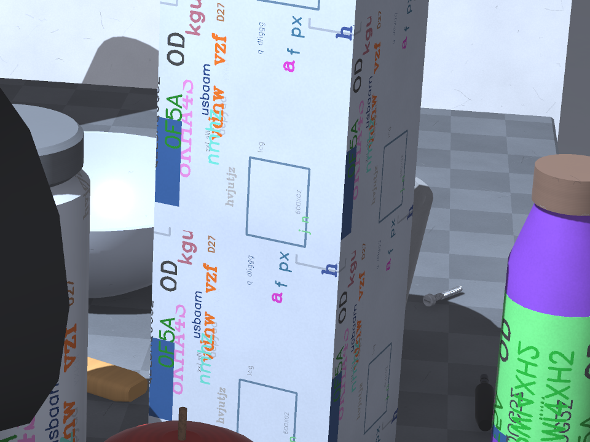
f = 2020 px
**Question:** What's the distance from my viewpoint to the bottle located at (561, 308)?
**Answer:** 73 cm

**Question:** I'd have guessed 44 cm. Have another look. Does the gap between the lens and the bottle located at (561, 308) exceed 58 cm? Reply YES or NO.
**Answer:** YES

